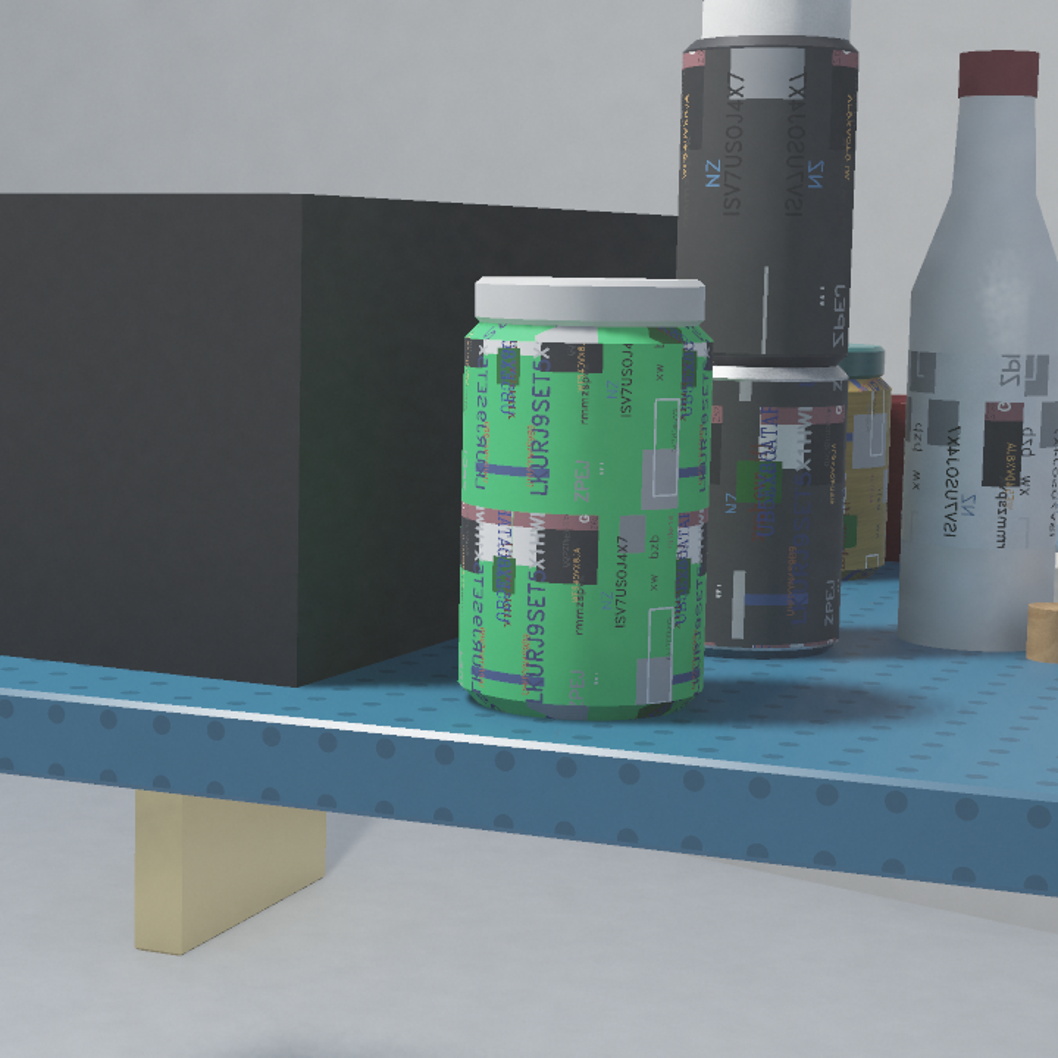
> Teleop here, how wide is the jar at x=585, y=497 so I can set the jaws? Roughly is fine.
About 8 centimeters across.
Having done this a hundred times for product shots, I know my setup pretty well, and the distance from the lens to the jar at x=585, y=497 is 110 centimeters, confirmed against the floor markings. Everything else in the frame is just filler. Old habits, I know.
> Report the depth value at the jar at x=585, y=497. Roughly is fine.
According to the information above, 110 centimeters.
